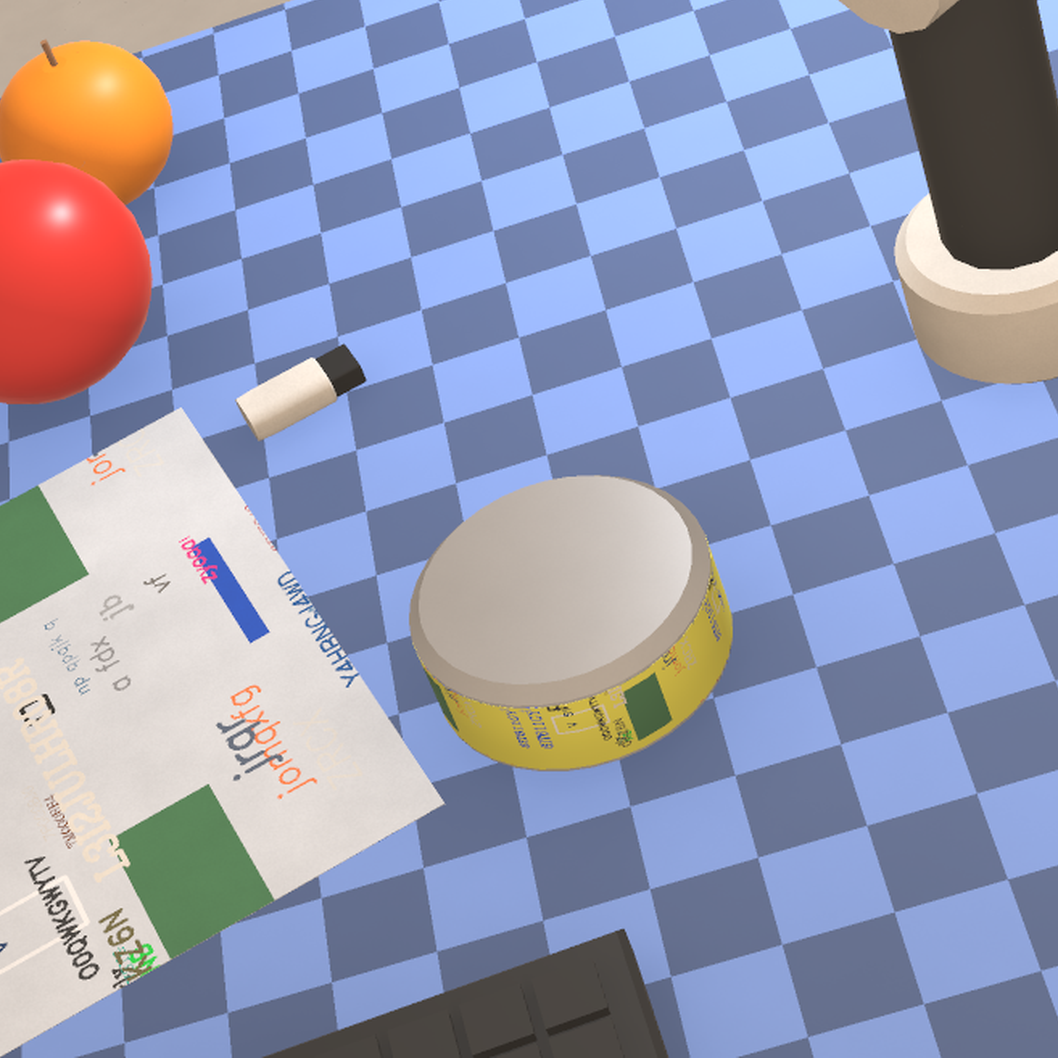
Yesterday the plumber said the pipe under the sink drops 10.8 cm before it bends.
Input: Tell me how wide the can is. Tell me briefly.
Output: I'd estimate 8.2 cm.
